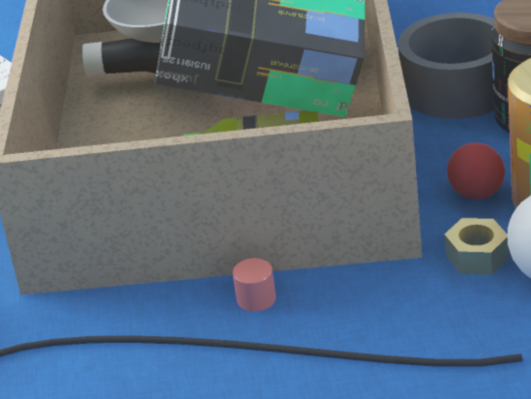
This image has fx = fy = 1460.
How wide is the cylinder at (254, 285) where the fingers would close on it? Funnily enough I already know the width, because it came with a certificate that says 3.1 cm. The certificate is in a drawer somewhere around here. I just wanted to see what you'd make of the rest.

3.1 cm

